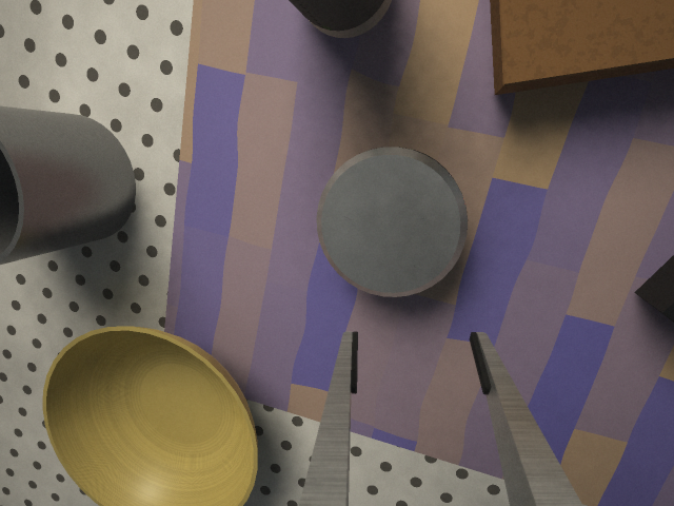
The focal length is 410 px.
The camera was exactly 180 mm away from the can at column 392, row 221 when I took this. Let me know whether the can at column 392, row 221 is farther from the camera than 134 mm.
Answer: Yes.
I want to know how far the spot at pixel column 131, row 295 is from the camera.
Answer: Depth: 259 mm.
